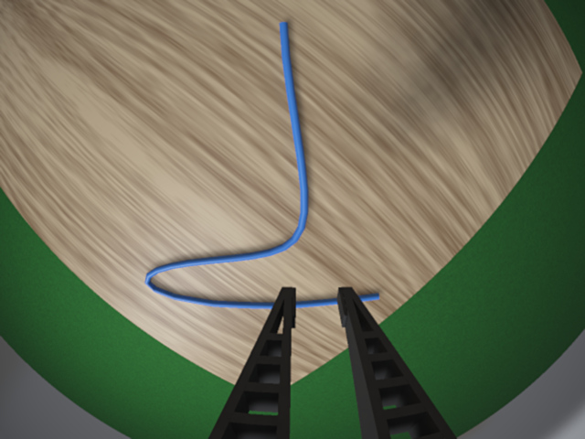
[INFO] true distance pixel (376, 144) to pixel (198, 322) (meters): 0.21
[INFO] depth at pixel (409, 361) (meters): 1.57
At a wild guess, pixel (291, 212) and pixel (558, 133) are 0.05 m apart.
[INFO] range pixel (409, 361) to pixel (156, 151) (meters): 2
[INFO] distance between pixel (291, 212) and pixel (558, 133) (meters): 1.95
